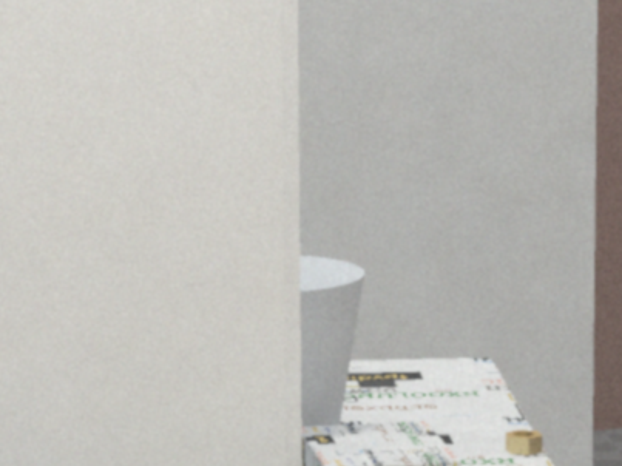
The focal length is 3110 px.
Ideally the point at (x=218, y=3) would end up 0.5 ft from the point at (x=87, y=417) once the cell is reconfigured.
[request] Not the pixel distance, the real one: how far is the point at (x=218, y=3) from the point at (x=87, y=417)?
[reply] approx 0.6 ft
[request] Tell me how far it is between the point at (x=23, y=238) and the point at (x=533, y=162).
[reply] Looks like 7 ft.
